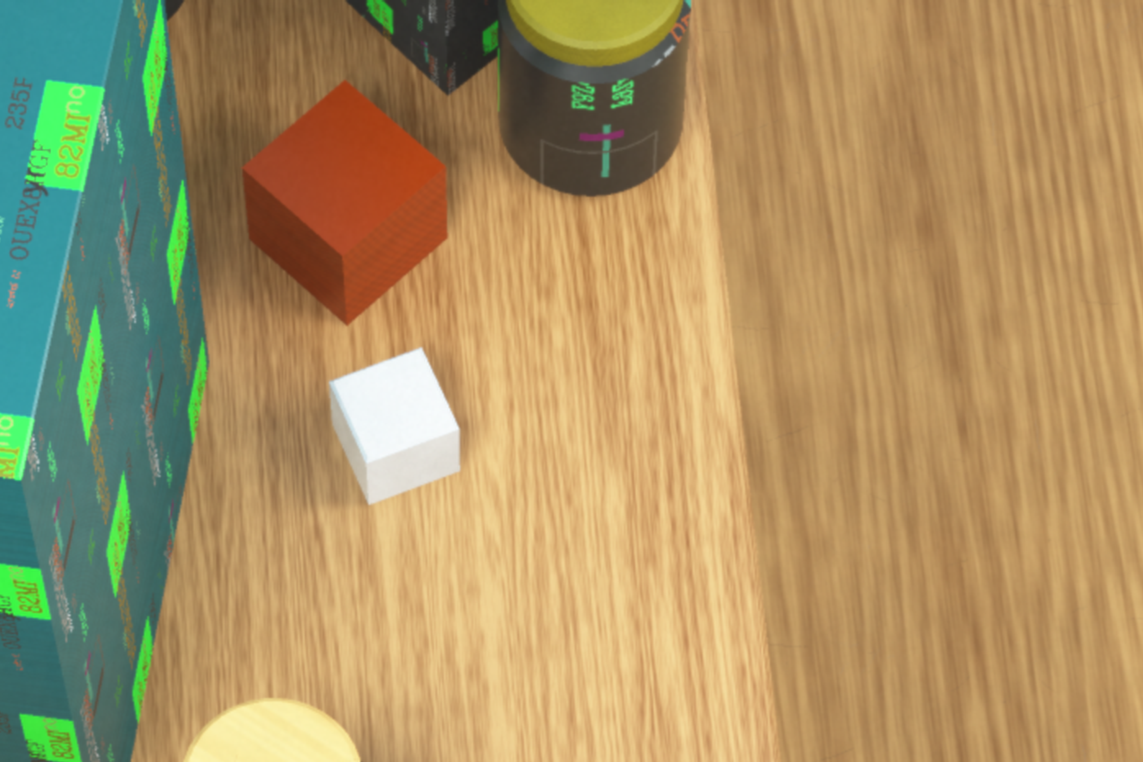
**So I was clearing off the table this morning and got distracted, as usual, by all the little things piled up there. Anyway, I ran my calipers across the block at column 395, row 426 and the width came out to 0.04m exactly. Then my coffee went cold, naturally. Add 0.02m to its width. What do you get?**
0.06m.

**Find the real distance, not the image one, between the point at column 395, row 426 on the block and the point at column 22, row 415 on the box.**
0.32m.

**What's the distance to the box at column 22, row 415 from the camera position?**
1.32m.

